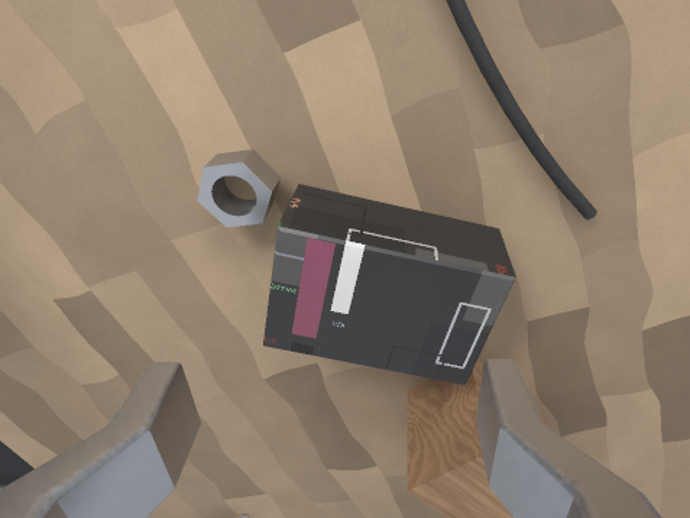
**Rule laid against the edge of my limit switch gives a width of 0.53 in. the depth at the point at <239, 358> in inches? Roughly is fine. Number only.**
7

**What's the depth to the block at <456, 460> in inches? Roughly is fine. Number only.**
6

